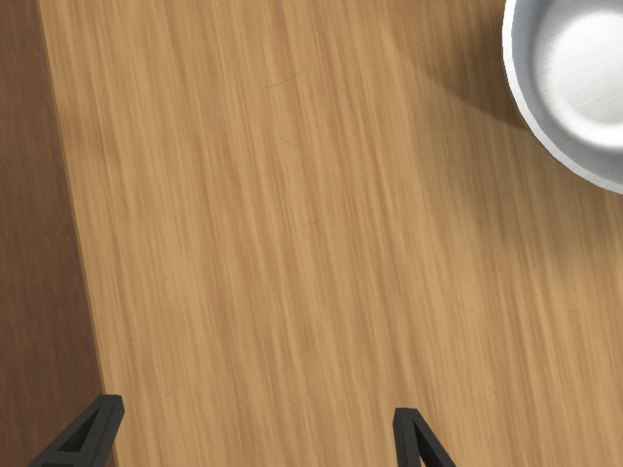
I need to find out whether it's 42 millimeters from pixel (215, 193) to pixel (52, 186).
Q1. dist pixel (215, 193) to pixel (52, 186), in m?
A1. 0.961 meters.

